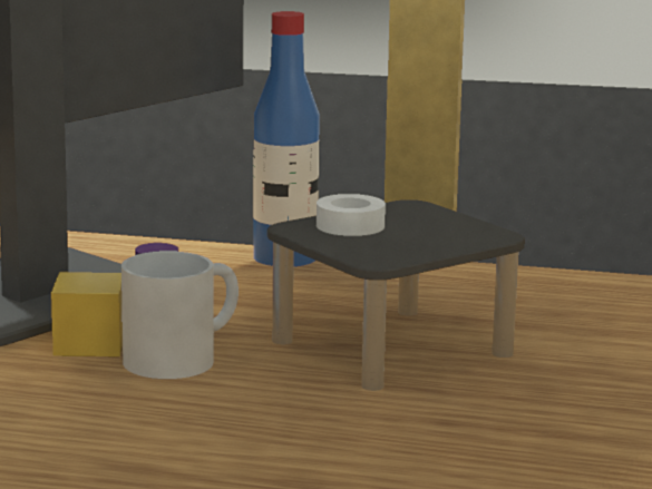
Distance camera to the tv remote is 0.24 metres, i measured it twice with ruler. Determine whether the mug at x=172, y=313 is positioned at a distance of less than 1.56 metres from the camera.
yes
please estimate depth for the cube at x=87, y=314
1.34 metres
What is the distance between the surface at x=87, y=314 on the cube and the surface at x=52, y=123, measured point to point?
0.19 metres
